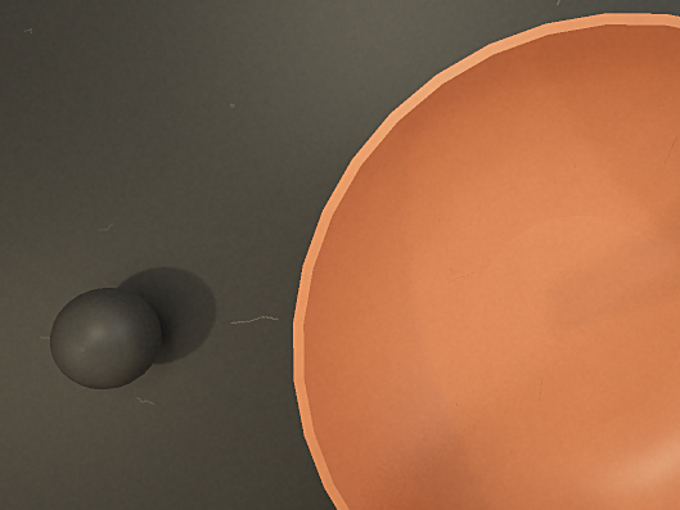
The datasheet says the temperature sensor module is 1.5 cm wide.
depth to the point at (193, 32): 23.4 cm
